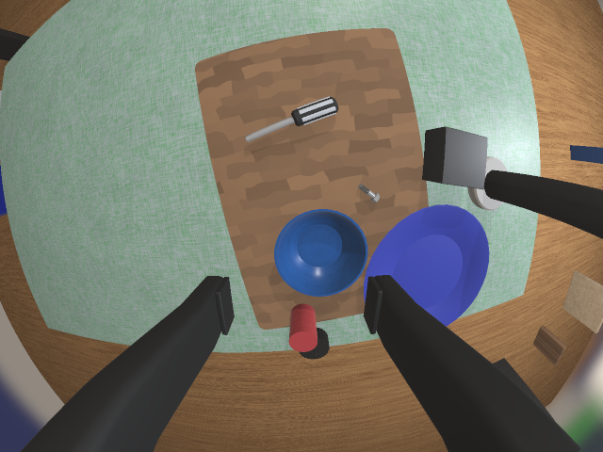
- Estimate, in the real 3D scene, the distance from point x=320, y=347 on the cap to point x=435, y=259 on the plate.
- Around 240 mm.
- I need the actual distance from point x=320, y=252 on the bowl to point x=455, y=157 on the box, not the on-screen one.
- Approximately 233 mm.
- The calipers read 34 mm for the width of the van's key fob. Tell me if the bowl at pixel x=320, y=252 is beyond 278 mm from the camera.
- yep
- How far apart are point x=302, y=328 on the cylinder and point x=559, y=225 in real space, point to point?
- roughly 2182 mm
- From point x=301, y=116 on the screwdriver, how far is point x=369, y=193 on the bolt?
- It comes to 139 mm.
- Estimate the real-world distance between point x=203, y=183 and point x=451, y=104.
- I'd say 399 mm.
